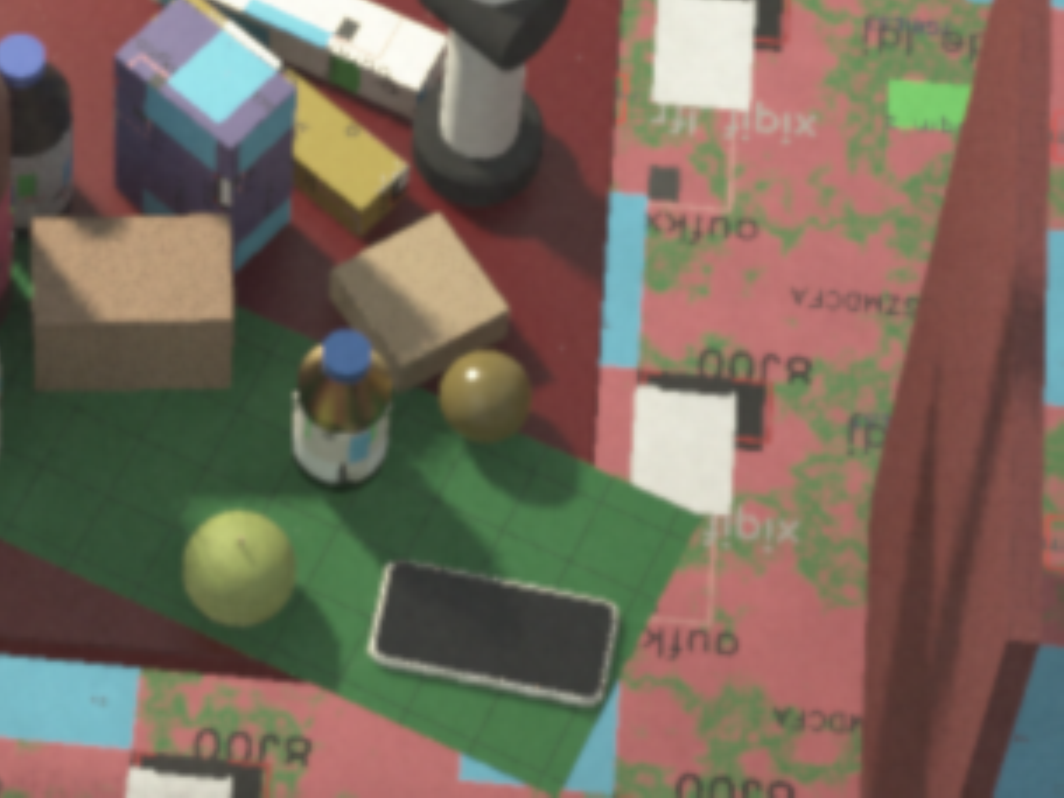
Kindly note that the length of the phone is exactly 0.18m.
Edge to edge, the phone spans 0.09m.
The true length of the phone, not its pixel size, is 0.18m.
